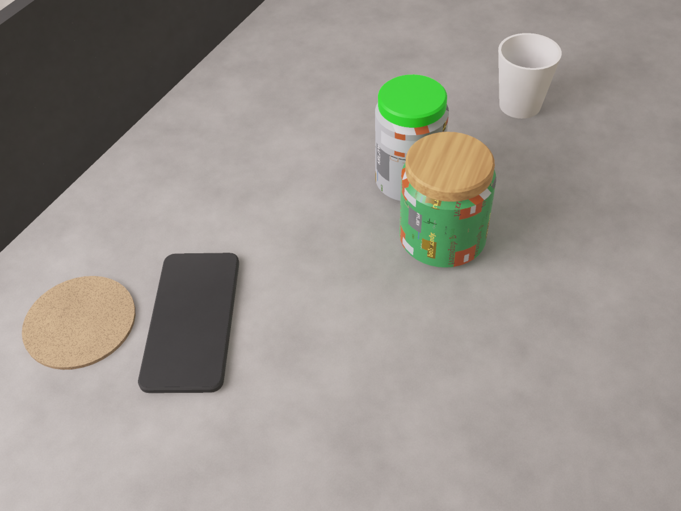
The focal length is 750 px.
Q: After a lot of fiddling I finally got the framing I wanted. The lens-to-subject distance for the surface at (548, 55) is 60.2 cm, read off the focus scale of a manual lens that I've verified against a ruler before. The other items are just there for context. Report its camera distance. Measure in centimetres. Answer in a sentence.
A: That's 60.2 cm.
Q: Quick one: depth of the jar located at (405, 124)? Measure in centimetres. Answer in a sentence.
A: That's 50.3 cm.
